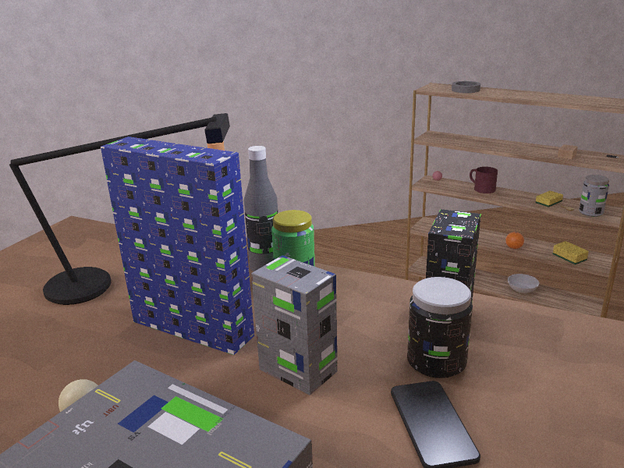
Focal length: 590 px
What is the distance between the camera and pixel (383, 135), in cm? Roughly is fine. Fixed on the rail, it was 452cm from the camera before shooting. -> 452cm.
